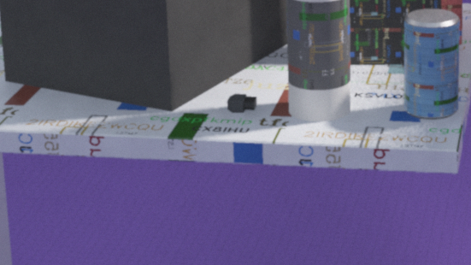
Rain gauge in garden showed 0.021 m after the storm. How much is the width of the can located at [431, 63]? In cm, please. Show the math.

Depth ≈ 172.5 cm
Opposite edges: (404, 64), (458, 64)
Size in pixels = 458 − 404 = 54 px
Focal length ≈ 1440 px
True size = depth × size in pixels / focal length = 172.5 × 54 / 1440 = 6.5 cm
